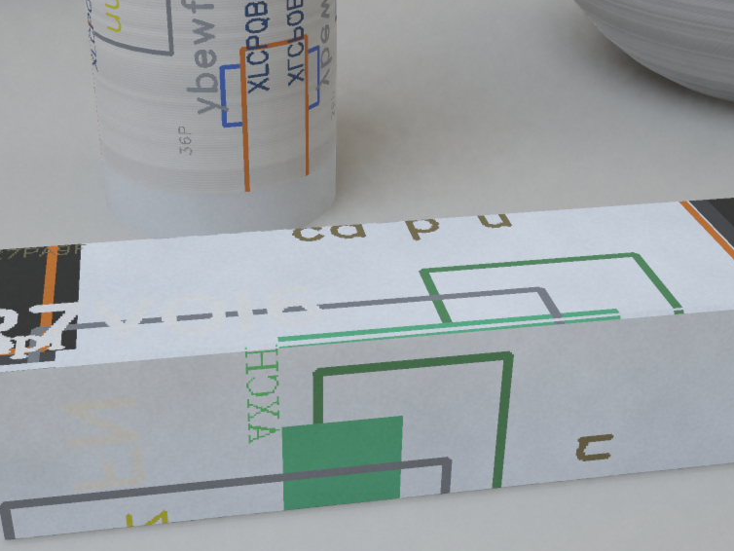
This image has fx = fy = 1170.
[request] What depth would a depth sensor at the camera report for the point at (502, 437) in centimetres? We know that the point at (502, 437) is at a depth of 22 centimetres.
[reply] 22 centimetres
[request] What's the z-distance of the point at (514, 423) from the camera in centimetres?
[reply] About 21.9 centimetres
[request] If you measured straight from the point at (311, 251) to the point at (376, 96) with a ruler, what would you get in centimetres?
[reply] About 18.8 centimetres
